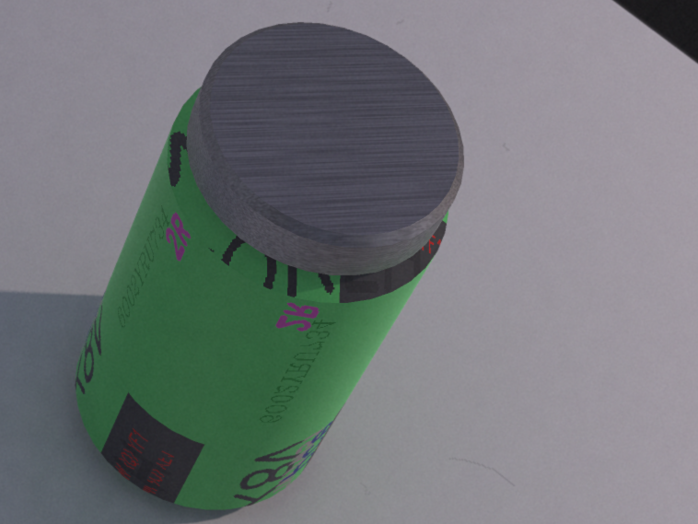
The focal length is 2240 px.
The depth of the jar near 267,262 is 48 cm.
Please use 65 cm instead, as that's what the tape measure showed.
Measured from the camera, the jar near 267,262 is 65 cm away.
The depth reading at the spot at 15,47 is 85 cm.
